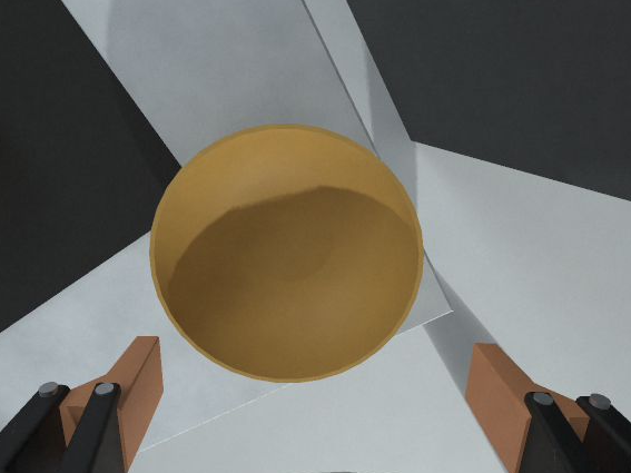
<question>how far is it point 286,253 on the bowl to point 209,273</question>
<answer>5.8cm or so.</answer>
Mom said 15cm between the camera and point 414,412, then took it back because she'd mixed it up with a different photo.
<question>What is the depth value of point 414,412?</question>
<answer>I'd say 135.1cm.</answer>
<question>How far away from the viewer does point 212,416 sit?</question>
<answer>It's roughly 36.3cm from the lens.</answer>
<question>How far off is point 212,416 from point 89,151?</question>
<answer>About 23.4cm apart.</answer>
